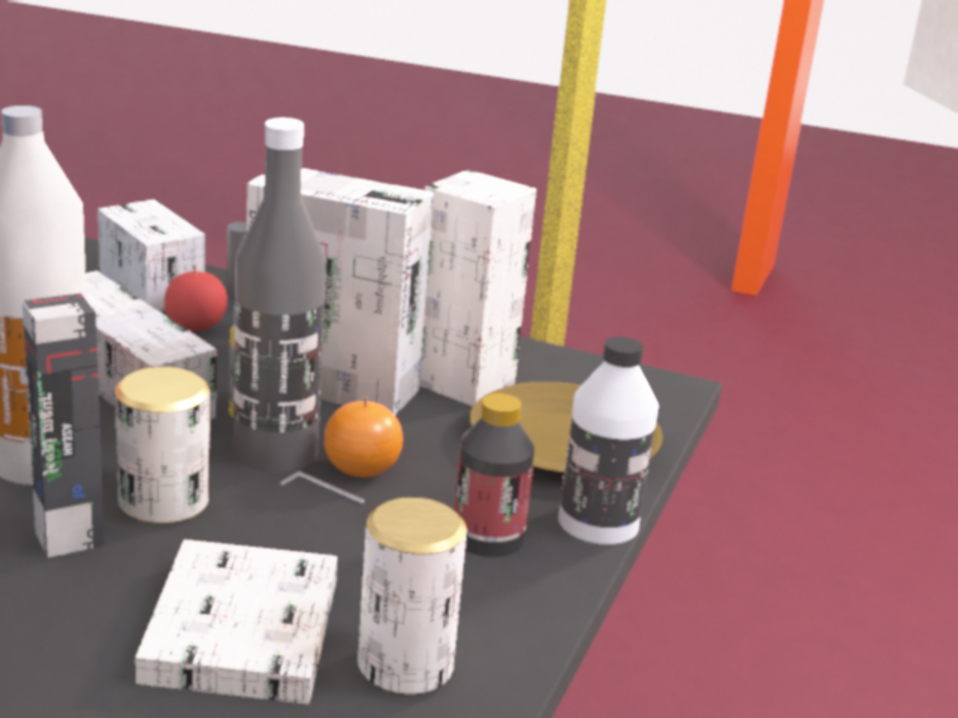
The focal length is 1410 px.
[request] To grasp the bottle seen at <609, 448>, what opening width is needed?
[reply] About 64 millimetres
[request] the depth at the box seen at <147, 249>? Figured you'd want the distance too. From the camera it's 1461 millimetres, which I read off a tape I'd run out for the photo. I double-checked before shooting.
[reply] 1461 millimetres
